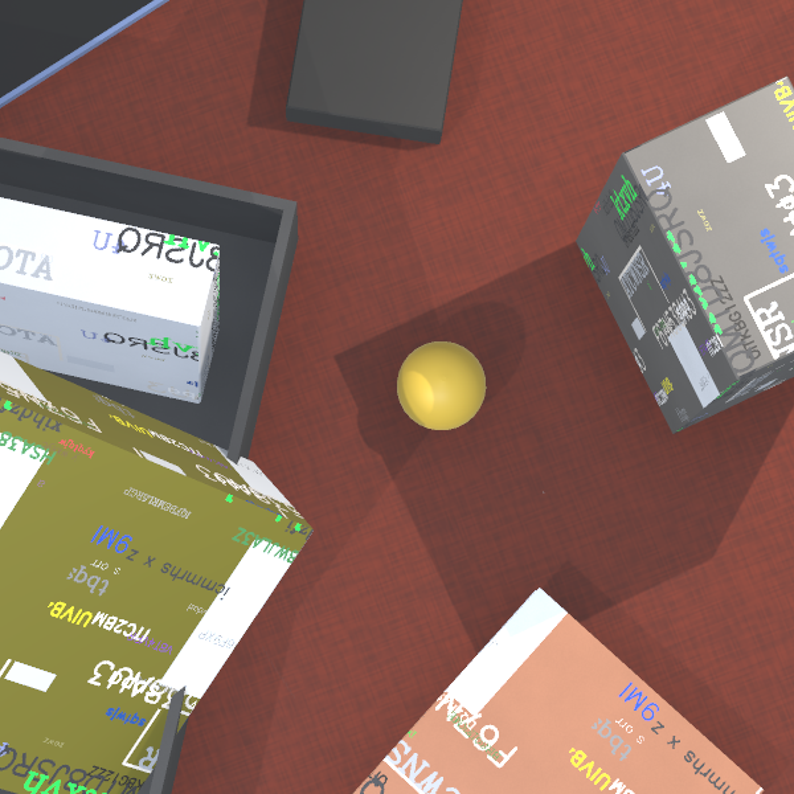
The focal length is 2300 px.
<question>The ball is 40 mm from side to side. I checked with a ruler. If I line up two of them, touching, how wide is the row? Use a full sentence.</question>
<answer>That comes to 80 mm.</answer>
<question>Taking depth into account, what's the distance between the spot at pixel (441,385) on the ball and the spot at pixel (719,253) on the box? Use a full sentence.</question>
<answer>The Euclidean distance from the spot at pixel (441,385) on the ball to the spot at pixel (719,253) on the box measures 168 mm.</answer>
